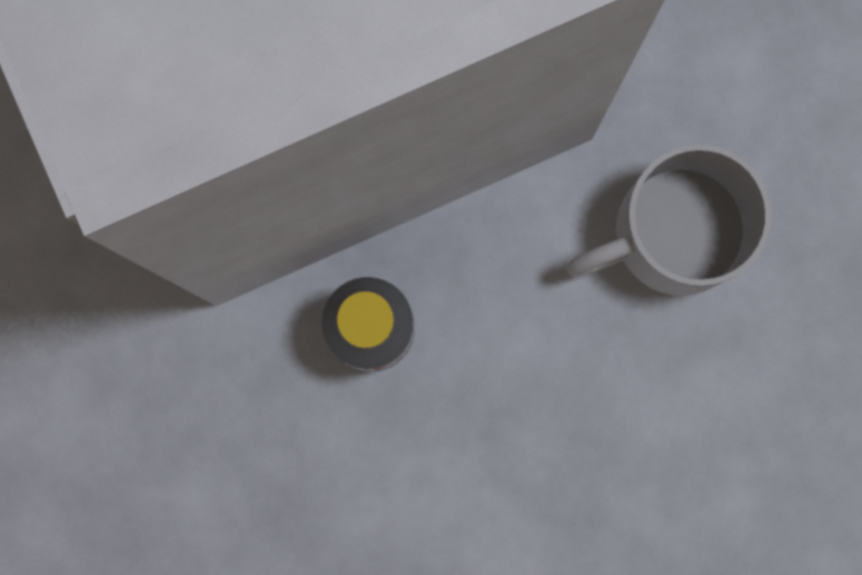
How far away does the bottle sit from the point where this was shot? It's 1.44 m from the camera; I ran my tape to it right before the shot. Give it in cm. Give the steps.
Distance from the camera ~ 144.0 cm (as stated)
No estimate is needed, so the answer is 144.0 cm.
